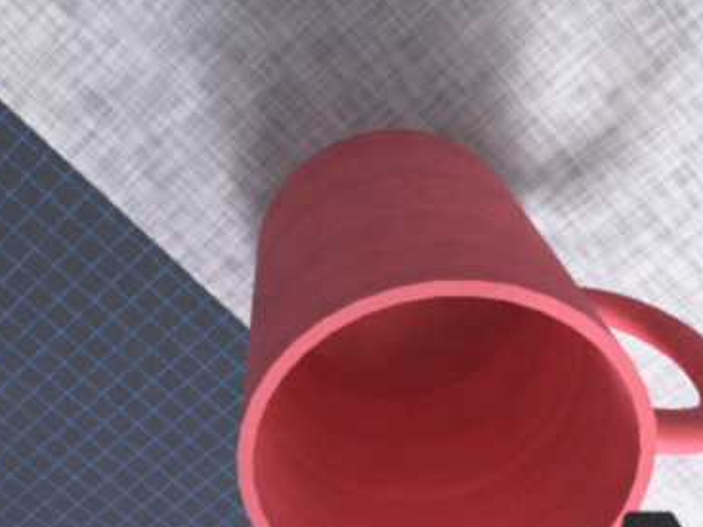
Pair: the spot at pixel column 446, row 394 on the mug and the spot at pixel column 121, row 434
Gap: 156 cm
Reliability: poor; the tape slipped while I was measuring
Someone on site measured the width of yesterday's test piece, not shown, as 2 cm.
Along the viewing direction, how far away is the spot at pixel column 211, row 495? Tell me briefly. Estimated at 144 cm.
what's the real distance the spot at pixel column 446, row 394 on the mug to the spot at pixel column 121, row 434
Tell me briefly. Close to 122 cm.
